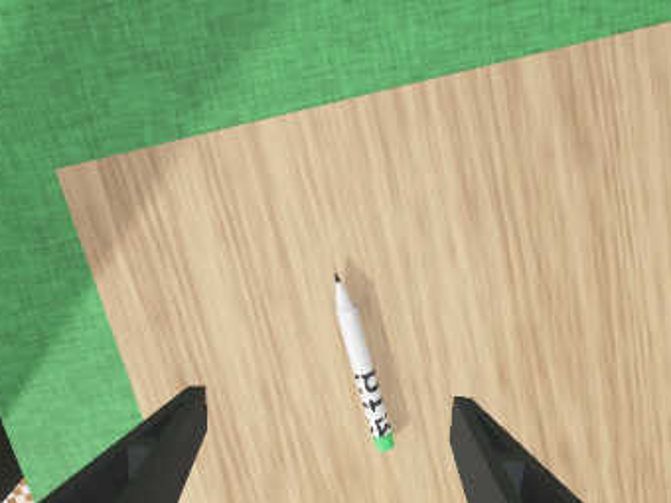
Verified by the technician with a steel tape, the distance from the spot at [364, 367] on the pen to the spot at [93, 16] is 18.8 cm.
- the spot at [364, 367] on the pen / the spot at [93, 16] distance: 18.8 cm
